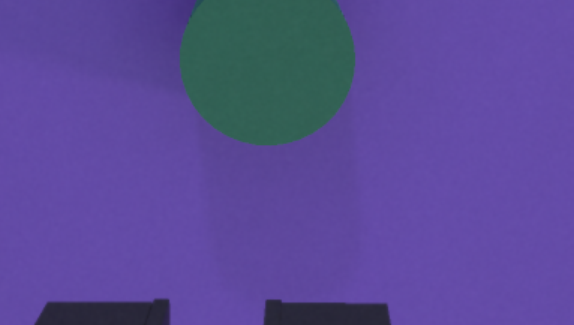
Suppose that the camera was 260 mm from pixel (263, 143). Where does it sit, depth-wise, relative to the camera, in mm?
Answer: 260 mm
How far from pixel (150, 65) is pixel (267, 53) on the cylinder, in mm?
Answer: ~46 mm
